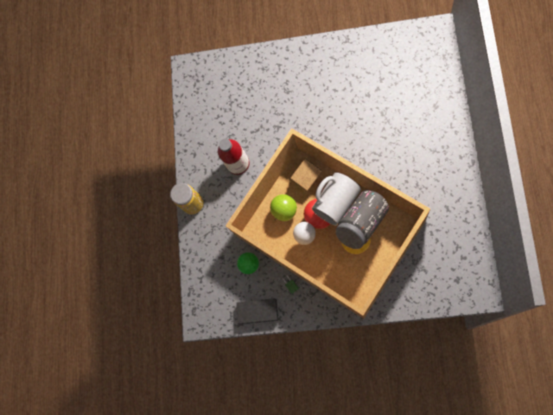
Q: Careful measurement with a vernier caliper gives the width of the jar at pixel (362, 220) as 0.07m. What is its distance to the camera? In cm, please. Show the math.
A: Physical span = 7.0 cm, as given
Edges: (348, 209), (375, 229)
Span in the image = sqrt((375 - 348)**2 + (229 - 209)**2) = 34 px
Focal length ~ 620 px
Distance = focal length * physical span / span in the image = 620 * 7.0 / 34 = 127.6 cm
